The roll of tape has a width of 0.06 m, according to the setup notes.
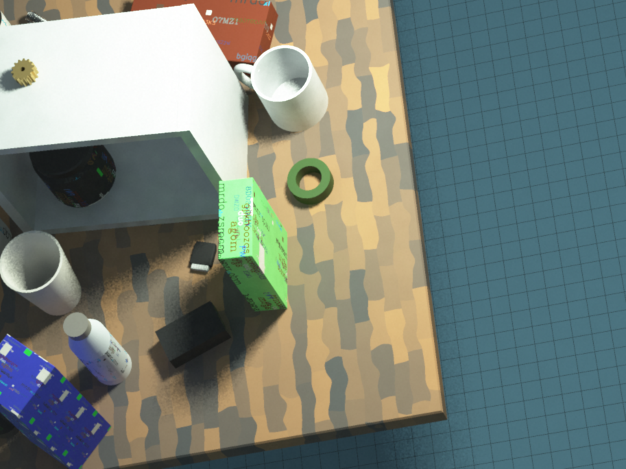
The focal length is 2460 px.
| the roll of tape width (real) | 0.06 m. |
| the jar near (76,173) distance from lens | 3.37 m. |
